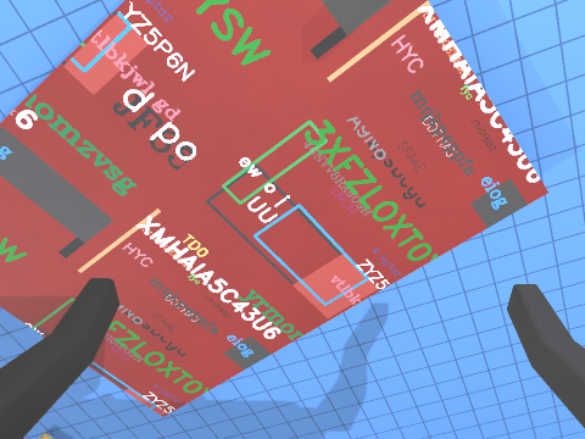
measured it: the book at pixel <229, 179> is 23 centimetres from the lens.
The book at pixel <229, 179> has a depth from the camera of 23 centimetres.
